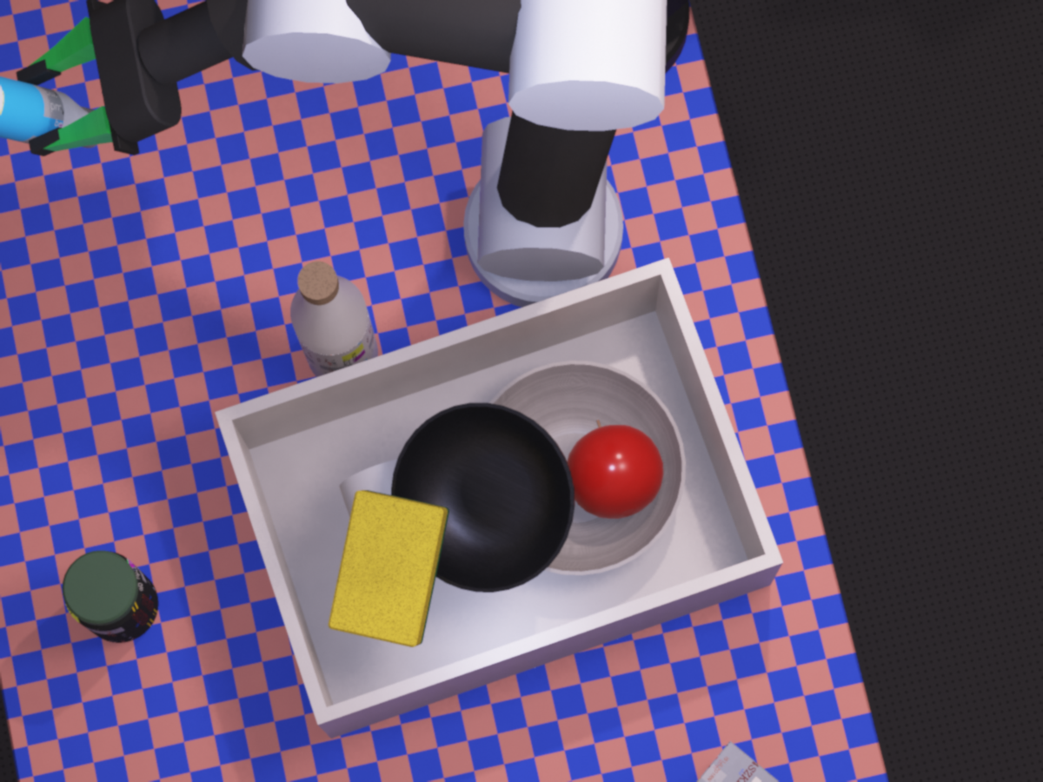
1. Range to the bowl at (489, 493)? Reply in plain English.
The camera sees the bowl at (489, 493) at a depth of 2.03m.
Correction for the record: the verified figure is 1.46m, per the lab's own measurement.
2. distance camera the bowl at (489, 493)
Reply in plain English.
The camera sees the bowl at (489, 493) at a depth of 1.46m.
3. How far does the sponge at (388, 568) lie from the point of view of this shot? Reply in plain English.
Along the camera's viewing axis, the sponge at (388, 568) is 1.43m out.
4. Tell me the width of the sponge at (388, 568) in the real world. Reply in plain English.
The width across the sponge at (388, 568) works out to 0.05m.
